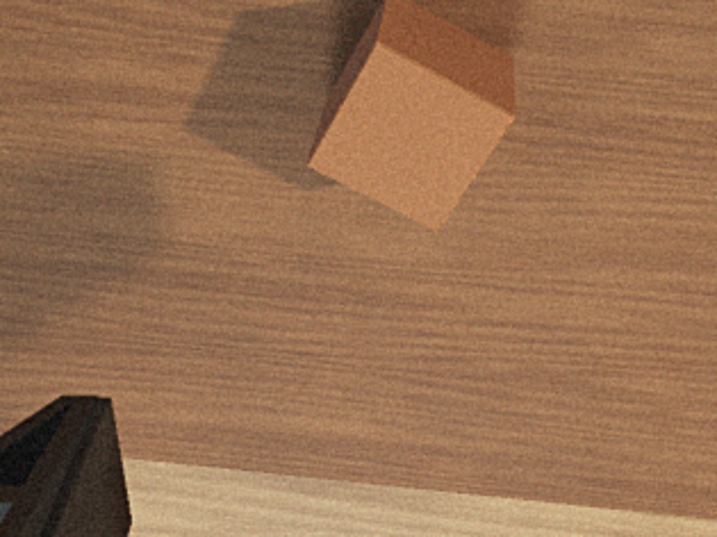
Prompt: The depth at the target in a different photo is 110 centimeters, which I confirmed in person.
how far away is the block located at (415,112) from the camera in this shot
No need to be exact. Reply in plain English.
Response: Roughly 17 centimeters from the viewpoint.

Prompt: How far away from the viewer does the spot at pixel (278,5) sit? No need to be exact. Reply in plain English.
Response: Depth: 19 centimeters.

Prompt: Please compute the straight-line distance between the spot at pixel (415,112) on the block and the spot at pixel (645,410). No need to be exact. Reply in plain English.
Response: It's about 10 centimeters.

